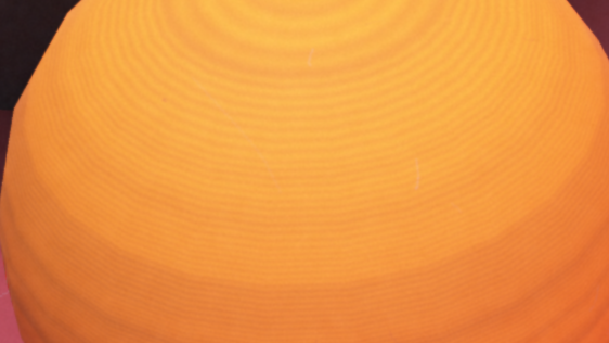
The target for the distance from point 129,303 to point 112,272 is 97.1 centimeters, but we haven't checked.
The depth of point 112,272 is 36.2 centimeters.
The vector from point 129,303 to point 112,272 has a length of 0.4 centimeters.
